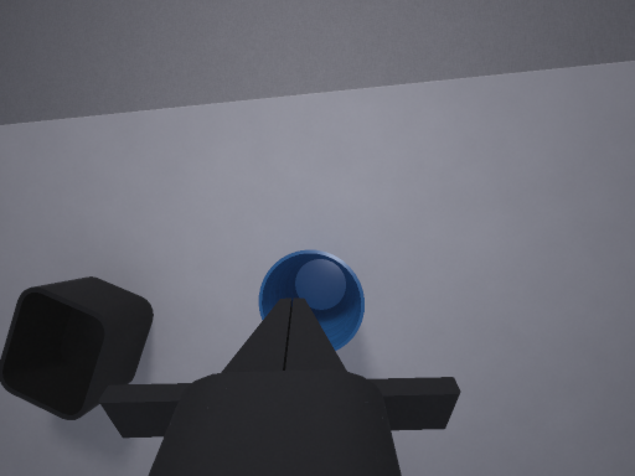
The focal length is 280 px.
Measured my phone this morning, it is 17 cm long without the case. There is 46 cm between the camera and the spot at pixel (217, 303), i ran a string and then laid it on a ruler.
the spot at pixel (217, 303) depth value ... 46 cm
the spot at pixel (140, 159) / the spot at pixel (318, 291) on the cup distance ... 37 cm
